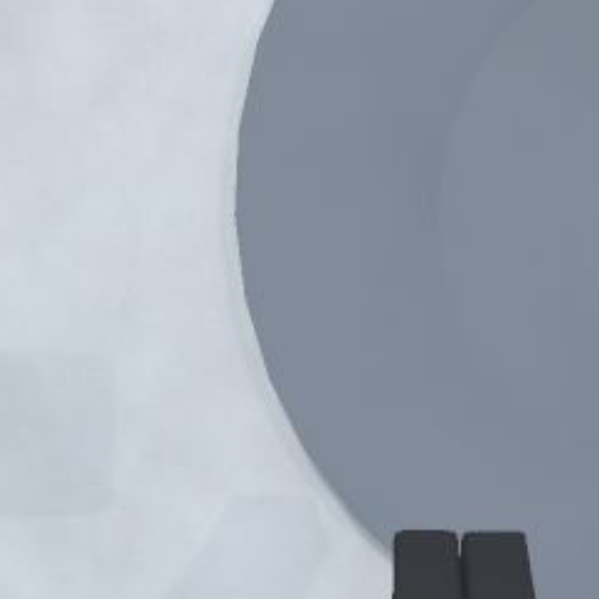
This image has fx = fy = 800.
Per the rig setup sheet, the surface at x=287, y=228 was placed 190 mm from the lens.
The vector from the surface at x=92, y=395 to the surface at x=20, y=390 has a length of 18 mm.
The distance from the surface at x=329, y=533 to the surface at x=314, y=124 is 98 mm.
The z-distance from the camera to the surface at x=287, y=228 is 190 mm.
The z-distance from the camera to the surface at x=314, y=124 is 192 mm.
